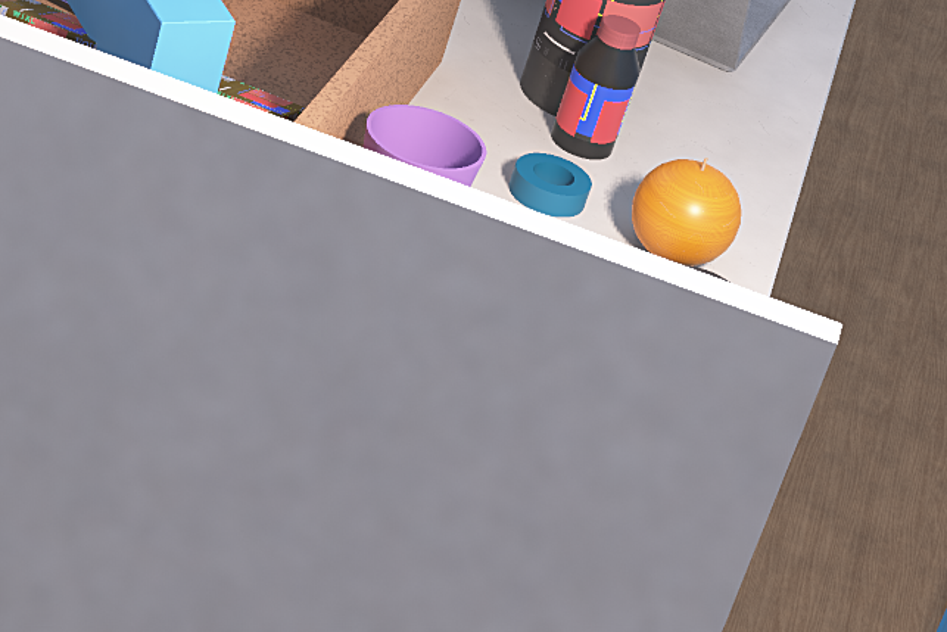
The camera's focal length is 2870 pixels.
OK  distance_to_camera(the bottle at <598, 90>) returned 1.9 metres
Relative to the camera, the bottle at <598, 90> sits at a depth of 1.9 metres.
